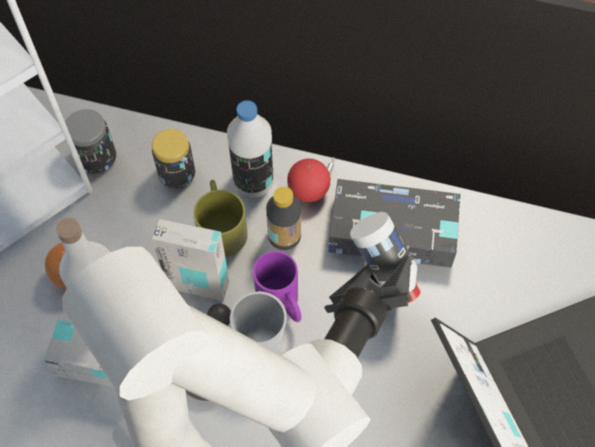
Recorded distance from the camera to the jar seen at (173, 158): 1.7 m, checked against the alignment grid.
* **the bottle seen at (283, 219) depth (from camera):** 1.6 m
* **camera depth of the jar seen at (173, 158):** 1.7 m
